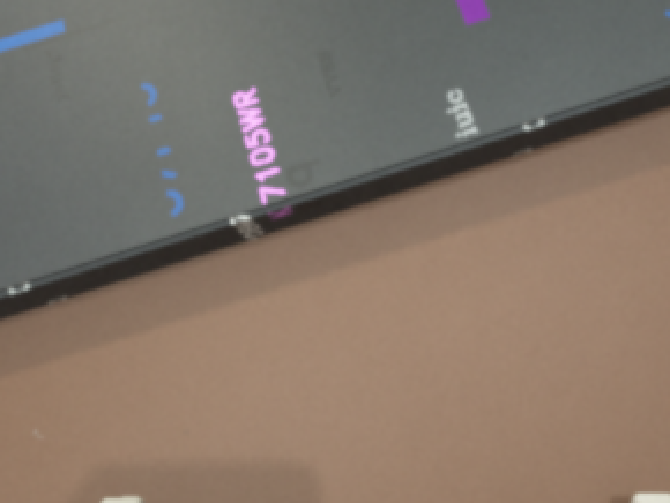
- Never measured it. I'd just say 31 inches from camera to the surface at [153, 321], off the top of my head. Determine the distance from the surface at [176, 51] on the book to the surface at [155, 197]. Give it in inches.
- Approximately 1.2 inches.
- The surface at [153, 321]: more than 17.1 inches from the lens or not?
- no
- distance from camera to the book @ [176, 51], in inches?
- About 4.2 inches from the camera.
